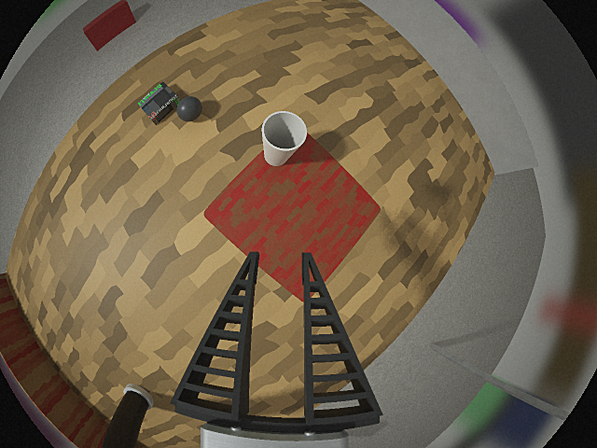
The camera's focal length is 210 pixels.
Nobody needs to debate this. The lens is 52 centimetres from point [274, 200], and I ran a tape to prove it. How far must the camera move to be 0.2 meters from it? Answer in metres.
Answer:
0.32
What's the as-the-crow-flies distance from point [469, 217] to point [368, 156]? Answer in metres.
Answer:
0.59
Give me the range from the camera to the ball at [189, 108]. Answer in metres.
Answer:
0.411
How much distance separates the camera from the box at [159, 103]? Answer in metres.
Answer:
0.414
